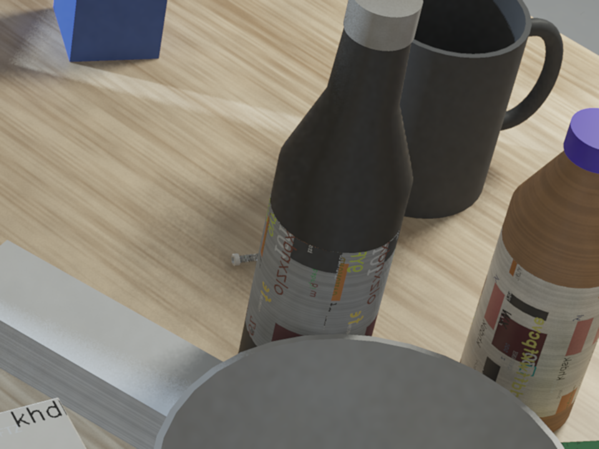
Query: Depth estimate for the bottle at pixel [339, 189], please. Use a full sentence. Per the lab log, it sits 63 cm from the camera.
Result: Relative to the camera, the bottle at pixel [339, 189] sits at a depth of 63 cm.
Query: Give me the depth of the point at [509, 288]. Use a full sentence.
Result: The camera sees the point at [509, 288] at a depth of 67.9 cm.
